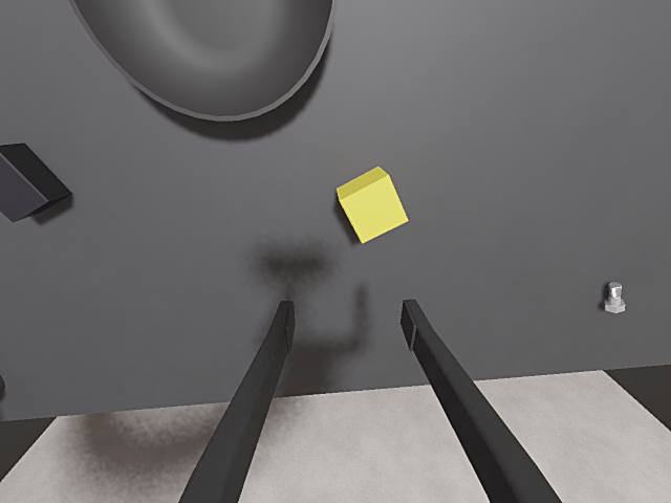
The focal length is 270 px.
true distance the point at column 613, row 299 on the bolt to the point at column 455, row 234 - 20 cm
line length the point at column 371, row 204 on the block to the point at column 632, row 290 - 34 cm
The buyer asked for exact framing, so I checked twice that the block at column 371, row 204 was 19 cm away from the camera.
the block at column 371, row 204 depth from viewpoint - 19 cm
